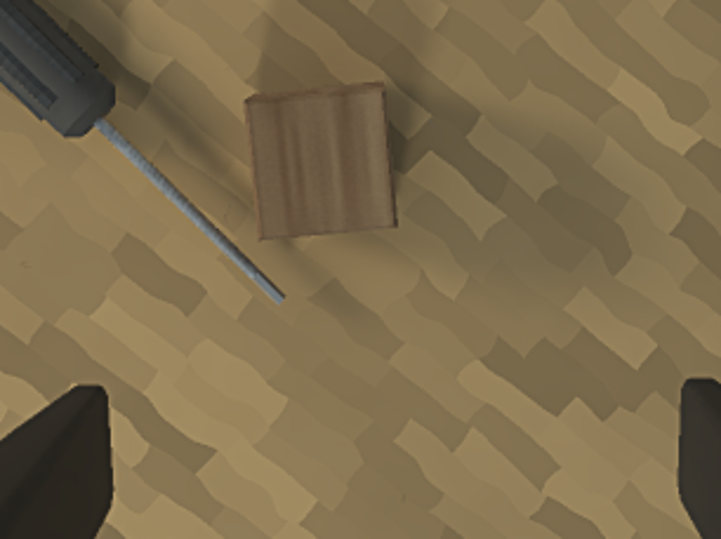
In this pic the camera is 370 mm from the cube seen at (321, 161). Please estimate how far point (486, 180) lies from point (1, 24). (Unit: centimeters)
17.4
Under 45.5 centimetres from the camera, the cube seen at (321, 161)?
yes
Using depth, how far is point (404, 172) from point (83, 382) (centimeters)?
14
